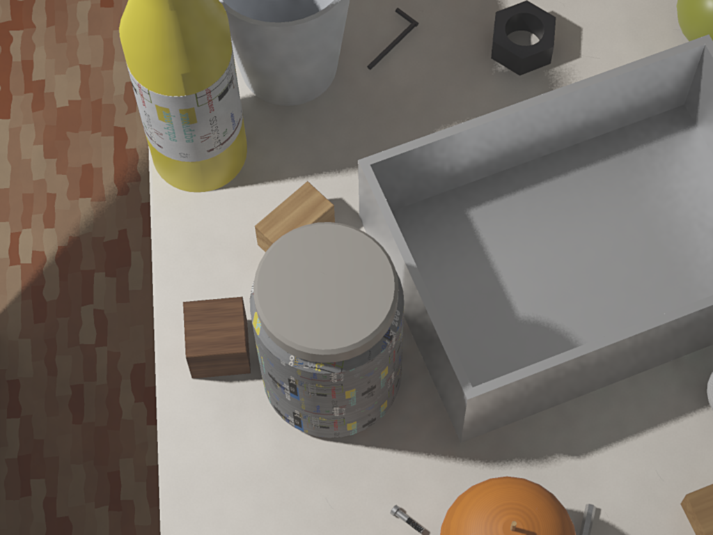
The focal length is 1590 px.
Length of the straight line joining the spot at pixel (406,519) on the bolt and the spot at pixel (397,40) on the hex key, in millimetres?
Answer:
318 millimetres
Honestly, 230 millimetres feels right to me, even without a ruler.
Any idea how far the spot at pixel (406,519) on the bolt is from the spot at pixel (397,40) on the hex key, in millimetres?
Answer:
318 millimetres
